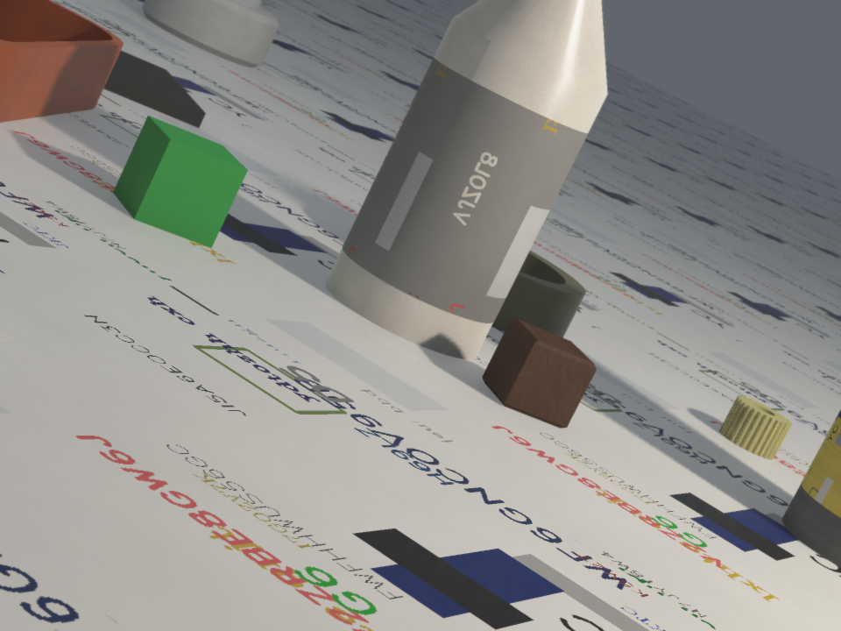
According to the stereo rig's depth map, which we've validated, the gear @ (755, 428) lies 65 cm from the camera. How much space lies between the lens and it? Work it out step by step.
Depth = 65.0 cm (as stated)
So the depth is 65.0 cm.
